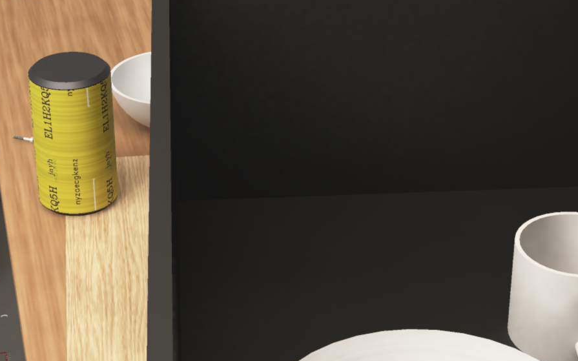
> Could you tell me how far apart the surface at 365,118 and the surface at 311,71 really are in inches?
Approximately 2.5 inches
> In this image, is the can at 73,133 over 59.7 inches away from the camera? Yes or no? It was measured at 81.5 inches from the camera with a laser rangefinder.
Yes
